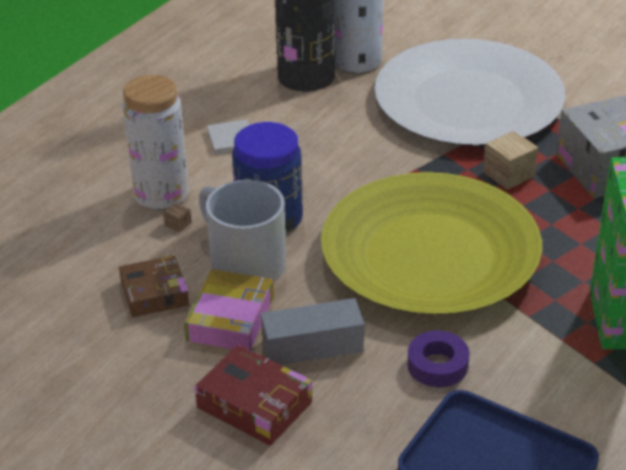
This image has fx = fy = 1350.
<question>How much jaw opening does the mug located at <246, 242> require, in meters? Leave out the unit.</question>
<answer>0.08</answer>
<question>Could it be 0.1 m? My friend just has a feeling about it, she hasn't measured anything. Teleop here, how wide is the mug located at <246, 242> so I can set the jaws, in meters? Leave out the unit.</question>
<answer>0.08</answer>
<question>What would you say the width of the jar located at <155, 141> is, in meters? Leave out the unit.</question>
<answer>0.06</answer>
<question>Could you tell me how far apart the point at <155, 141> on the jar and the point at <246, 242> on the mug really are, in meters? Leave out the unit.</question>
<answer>0.17</answer>
